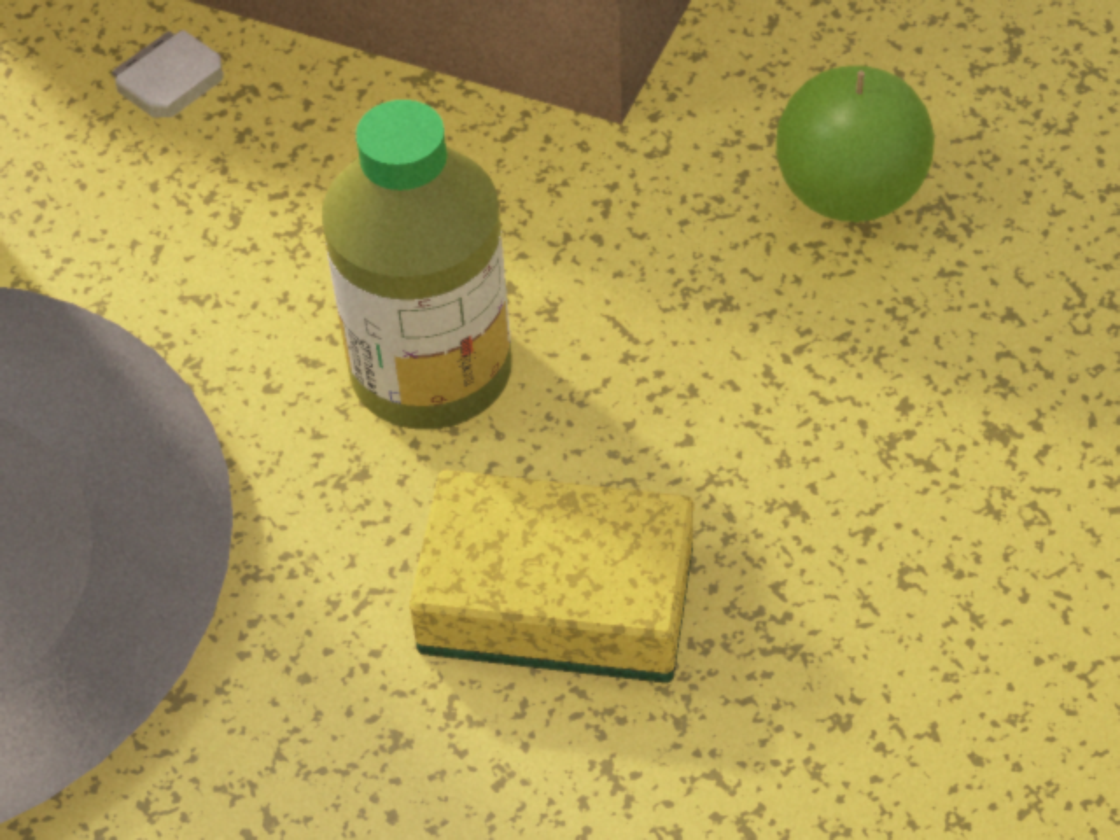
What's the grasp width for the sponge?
~64 millimeters
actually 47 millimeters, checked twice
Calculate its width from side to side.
47 millimeters
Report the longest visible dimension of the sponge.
~67 millimeters
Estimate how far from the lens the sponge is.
~593 millimeters
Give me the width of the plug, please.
~30 millimeters
